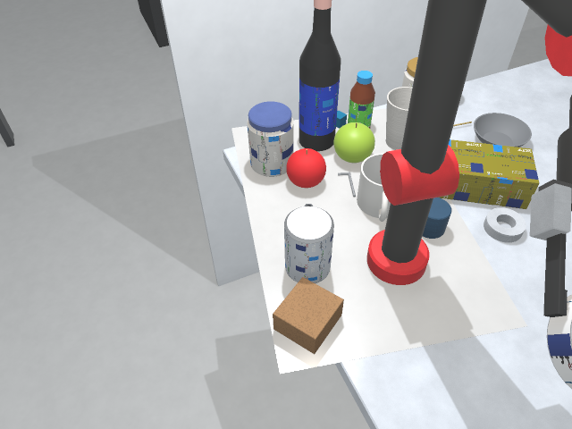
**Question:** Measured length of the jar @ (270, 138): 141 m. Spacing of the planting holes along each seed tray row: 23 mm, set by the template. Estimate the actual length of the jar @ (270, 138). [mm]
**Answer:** 141 m can't be right. It looks like about 141 mm.

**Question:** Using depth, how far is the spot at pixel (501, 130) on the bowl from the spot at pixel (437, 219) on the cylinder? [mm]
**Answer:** They're about 363 mm apart.

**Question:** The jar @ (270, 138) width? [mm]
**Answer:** Around 82 mm, I'd say.

